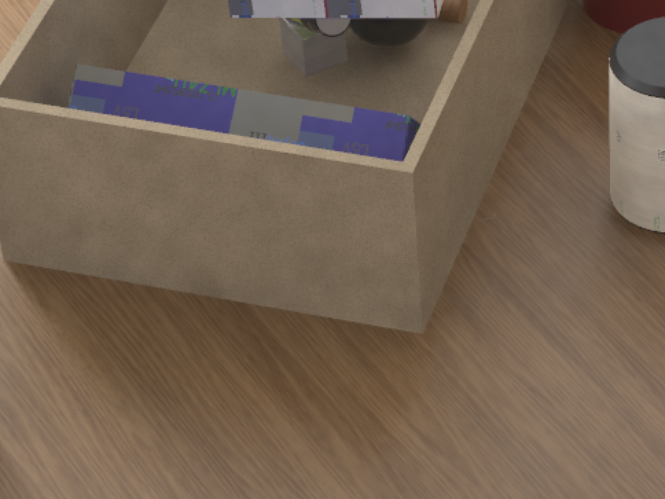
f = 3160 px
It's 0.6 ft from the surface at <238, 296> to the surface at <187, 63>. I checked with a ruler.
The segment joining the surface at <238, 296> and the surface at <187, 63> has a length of 0.6 ft.
